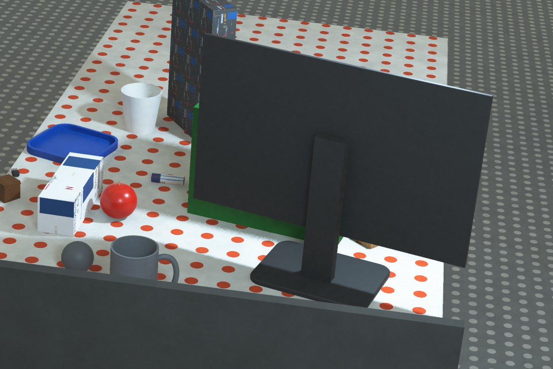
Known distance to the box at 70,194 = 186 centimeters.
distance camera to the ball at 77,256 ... 175 centimeters
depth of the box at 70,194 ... 186 centimeters
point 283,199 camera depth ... 179 centimeters
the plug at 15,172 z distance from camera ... 201 centimeters
